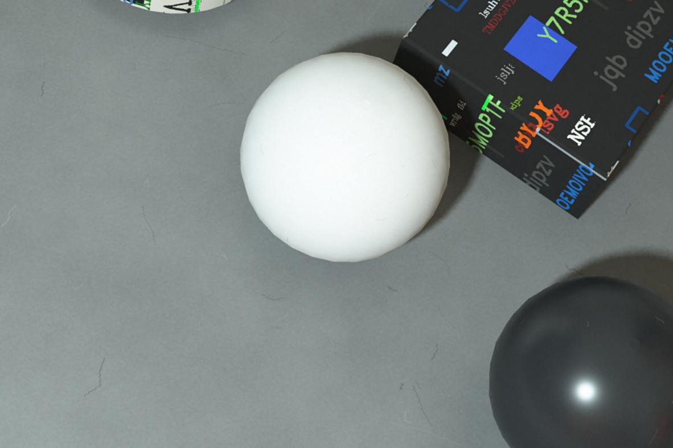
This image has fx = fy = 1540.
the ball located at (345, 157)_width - 6 cm
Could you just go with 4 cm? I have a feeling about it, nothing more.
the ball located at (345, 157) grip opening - 6 cm
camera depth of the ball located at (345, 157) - 39 cm
